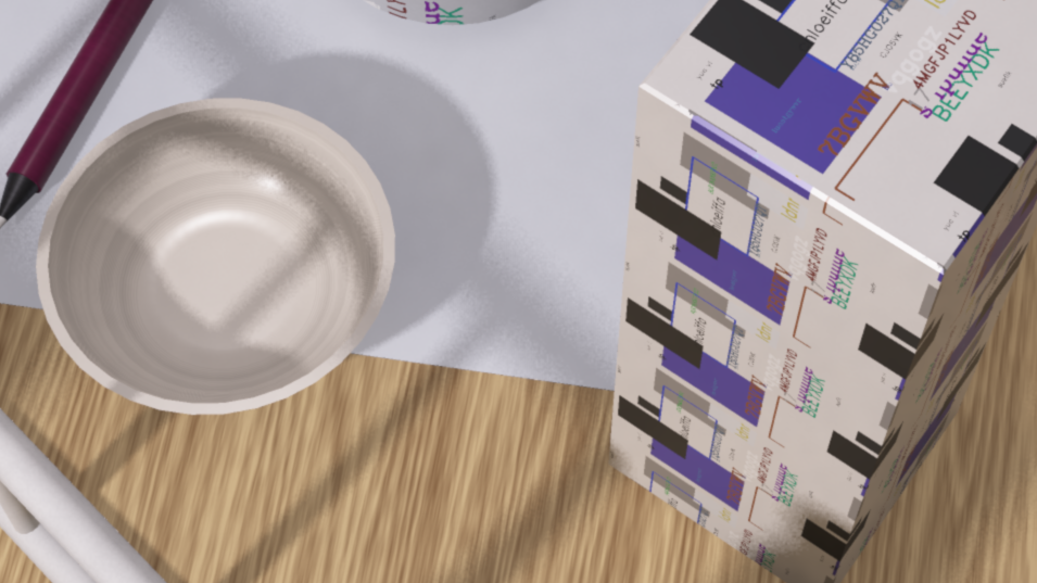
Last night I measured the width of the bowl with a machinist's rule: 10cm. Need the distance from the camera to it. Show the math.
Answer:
True span = 10.0 cm (given)
Edge pixels: (37, 256), (393, 256)
Span in pixels = 393 - 37 = 356 px
Focal length ~ 2270 px
Distance from the camera = focal length * true span / span in pixels = 2270 * 10.0 / 356 = 63.8 cm
